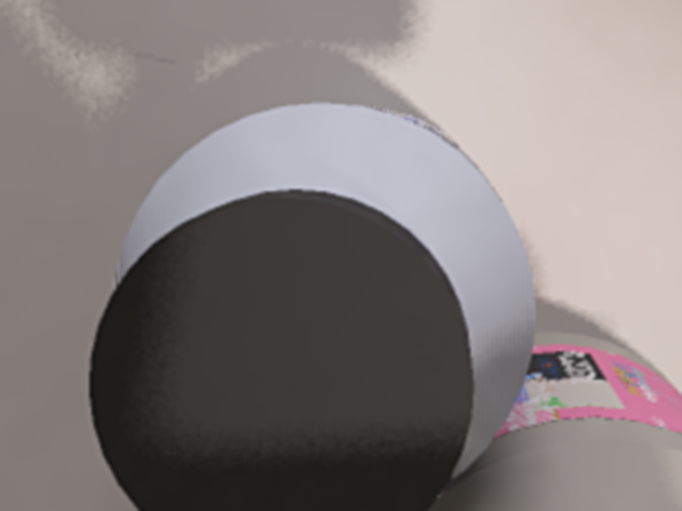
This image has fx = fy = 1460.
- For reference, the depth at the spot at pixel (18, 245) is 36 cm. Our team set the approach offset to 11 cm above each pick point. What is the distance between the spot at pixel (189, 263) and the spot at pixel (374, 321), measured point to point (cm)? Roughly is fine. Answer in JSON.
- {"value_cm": 2}
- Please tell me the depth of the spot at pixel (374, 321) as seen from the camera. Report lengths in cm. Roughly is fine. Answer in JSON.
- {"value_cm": 16}
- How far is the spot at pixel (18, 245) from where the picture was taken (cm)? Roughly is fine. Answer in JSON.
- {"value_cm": 36}
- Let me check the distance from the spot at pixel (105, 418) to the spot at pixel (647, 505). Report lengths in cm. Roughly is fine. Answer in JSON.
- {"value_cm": 10}
